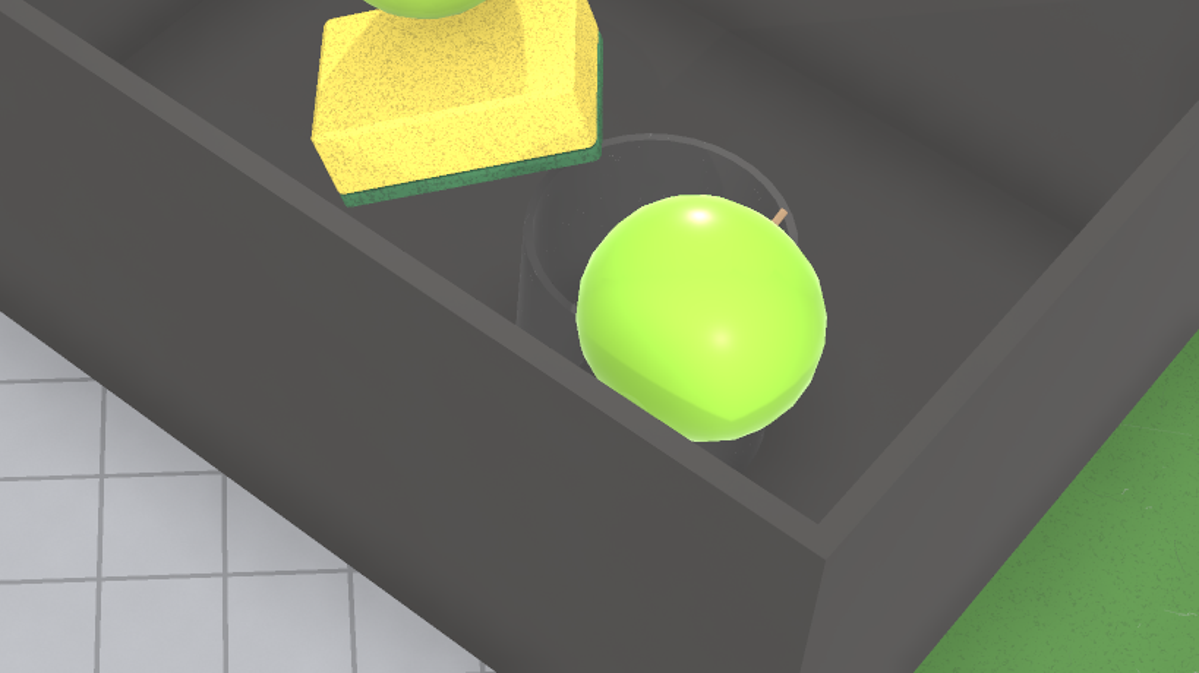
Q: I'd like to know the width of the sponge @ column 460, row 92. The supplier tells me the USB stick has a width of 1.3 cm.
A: Around 5.8 cm across.
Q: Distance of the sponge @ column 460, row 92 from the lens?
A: Maybe 94.8 cm.
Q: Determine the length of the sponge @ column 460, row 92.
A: Roughly 10.2 cm.
